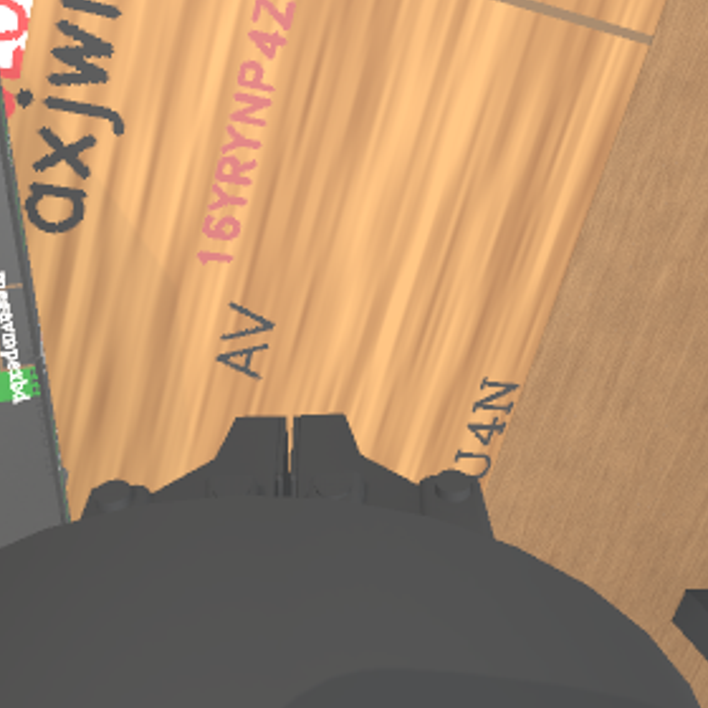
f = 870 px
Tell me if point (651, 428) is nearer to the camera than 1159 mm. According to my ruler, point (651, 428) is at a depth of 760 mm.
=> yes
